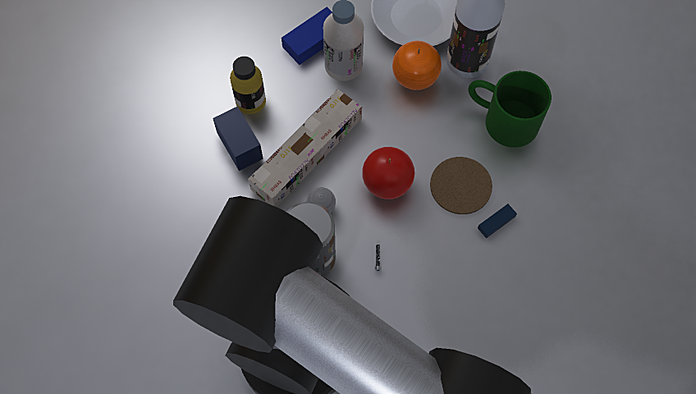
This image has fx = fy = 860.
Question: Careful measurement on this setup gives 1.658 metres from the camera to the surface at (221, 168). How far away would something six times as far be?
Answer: That comes to 9.948 metres.

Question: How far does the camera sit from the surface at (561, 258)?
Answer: That's 1.588 metres.

